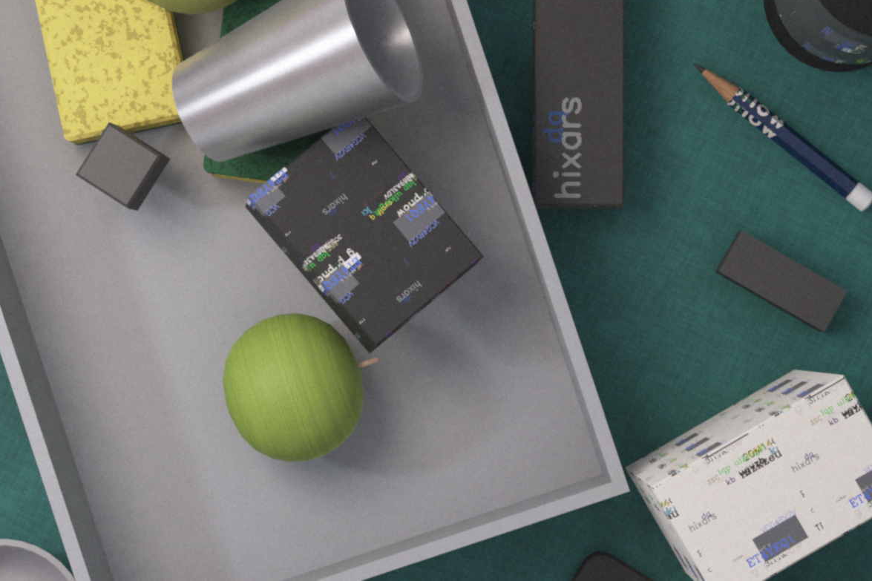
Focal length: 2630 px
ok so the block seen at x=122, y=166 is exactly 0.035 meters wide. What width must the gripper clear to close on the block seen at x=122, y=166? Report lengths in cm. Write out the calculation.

True size = 3.5 cm (given)
Answer: 3.5 cm
